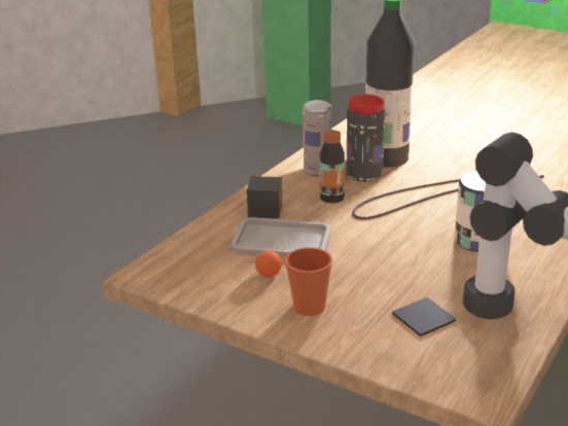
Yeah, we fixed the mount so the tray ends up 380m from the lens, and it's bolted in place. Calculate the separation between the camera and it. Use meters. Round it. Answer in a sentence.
I think there's been a mix-up: it looks like 1.4m, not 380m.
